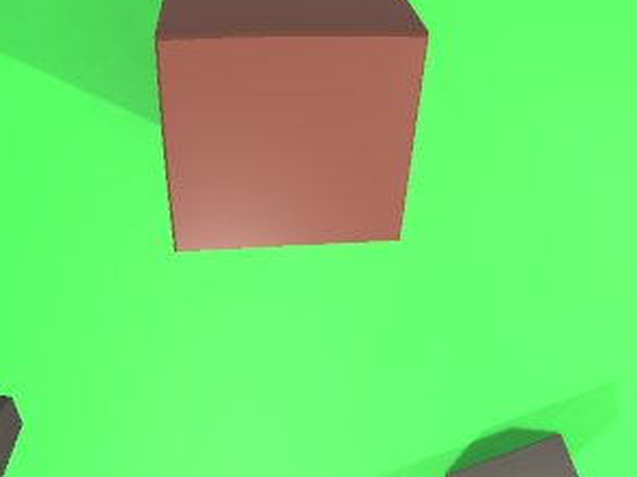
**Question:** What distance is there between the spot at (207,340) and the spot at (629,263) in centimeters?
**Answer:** 17.9 centimetres

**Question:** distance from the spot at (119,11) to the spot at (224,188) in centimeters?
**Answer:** 6.8 centimetres

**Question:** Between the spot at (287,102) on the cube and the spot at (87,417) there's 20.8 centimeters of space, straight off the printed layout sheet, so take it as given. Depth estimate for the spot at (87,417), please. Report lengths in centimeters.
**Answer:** 29.7 centimetres

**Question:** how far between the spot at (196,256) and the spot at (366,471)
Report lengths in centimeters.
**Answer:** 17.1 centimetres

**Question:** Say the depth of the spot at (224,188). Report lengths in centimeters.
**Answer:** 16.1 centimetres

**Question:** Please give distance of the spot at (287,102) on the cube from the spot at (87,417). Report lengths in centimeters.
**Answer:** 20.8 centimetres

